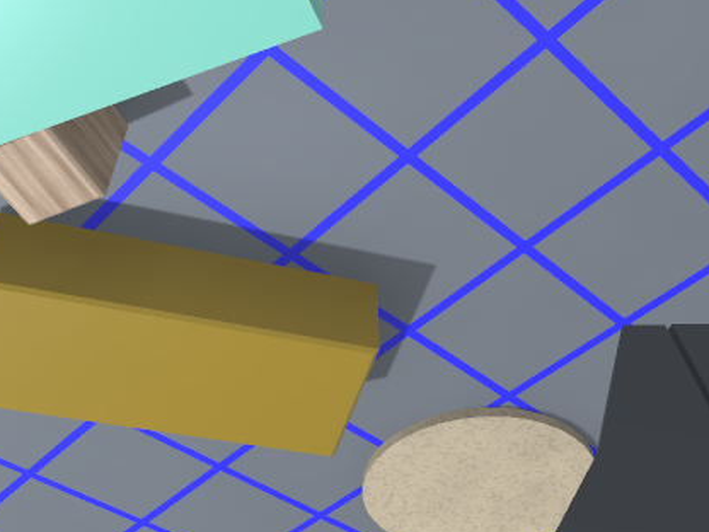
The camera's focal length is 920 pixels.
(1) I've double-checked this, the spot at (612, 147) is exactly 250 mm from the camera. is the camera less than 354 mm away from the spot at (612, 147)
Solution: yep
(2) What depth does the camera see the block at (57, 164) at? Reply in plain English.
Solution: Depth: 215 mm.
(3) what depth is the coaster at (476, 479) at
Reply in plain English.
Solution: The depth is 351 mm.
